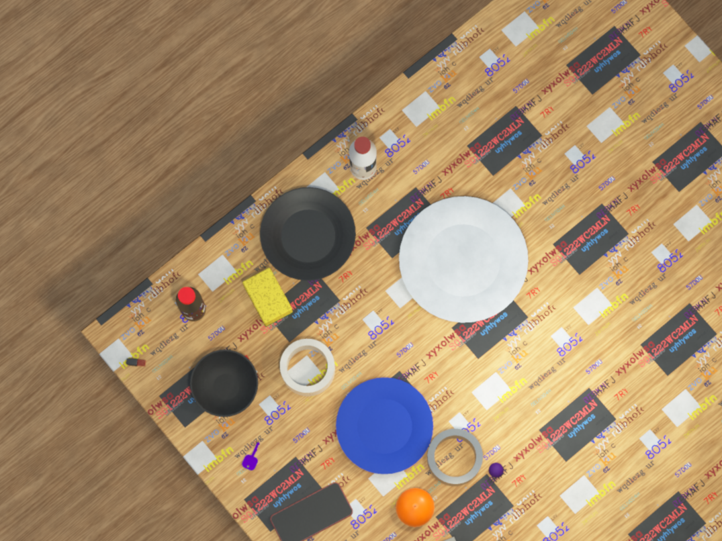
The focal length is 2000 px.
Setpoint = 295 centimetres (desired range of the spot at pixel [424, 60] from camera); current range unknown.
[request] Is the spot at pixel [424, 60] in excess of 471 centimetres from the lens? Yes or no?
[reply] no
